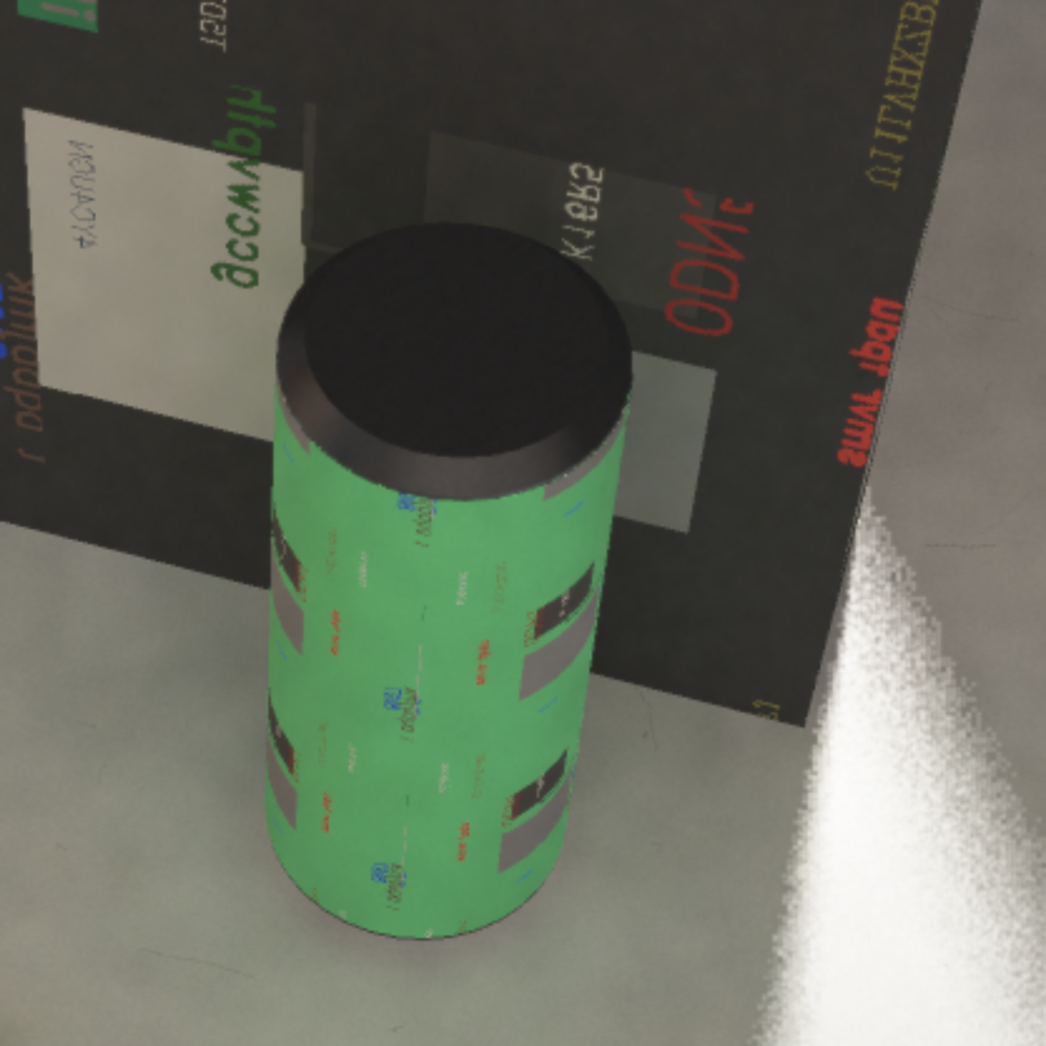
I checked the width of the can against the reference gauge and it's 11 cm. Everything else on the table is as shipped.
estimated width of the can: 11 cm.
